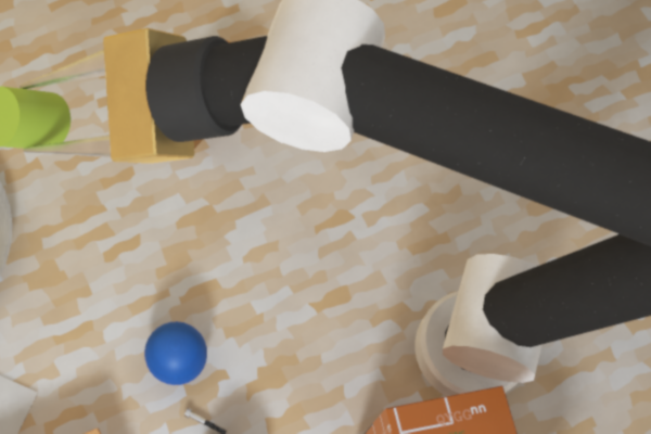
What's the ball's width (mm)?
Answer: 55 mm, roughly.
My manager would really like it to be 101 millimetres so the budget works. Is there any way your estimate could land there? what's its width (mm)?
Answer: Somewhere near 55 mm.
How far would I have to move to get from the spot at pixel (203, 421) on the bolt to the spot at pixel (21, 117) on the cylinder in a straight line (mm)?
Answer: I'd say 331 mm.
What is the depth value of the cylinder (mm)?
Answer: Around 830 mm.
